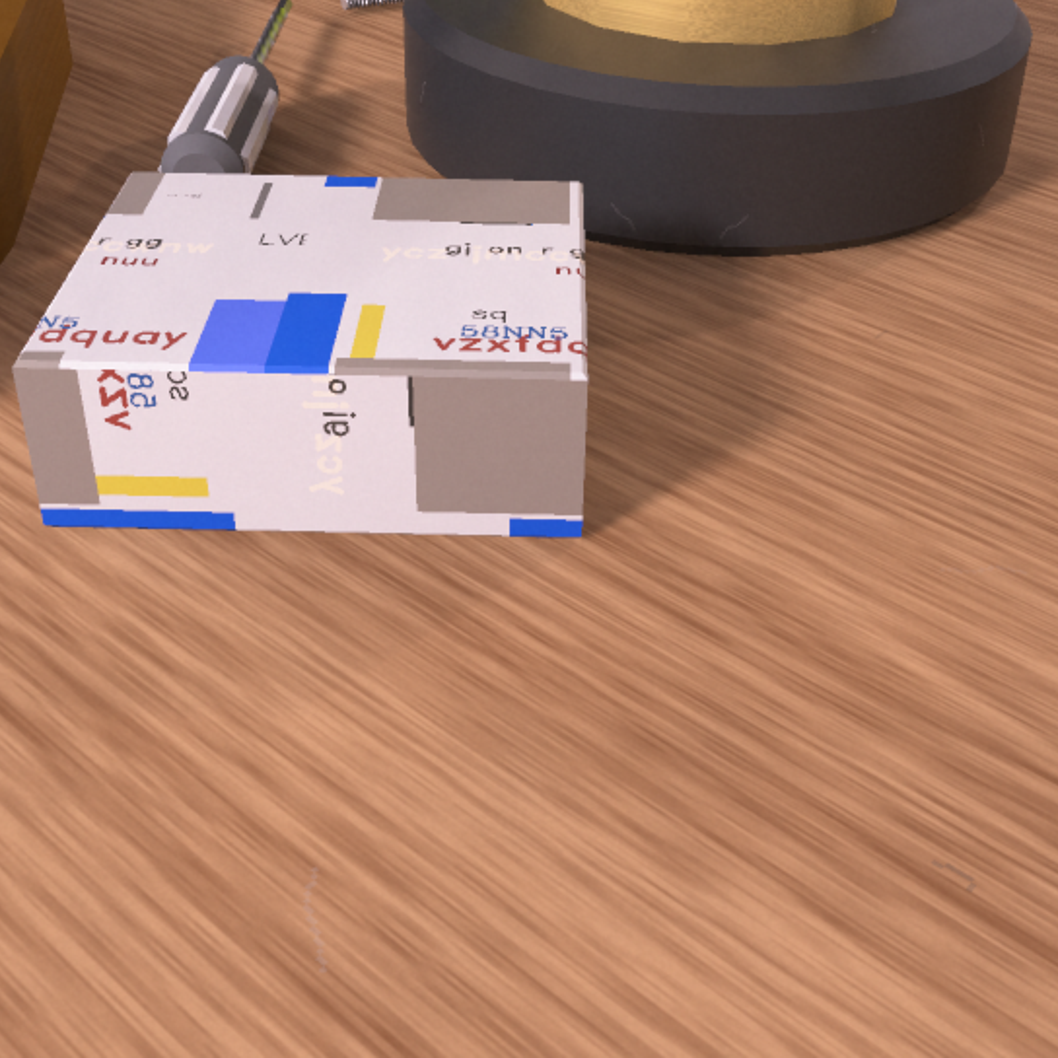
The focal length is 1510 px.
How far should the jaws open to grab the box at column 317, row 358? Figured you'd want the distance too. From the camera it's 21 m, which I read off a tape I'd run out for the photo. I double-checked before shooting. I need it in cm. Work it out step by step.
21 m can't be right, so I'll go by the picture.
Distance from the camera ≈ 20.9 cm
Edge pixels: (26, 347), (586, 360)
Size in the image = √((586 − 26)² + (360 − 347)²) = 560 px
Real size = distance from the camera × size in the image ÷ focal length = 20.9 × 560 ÷ 1510 = 7.8 cm
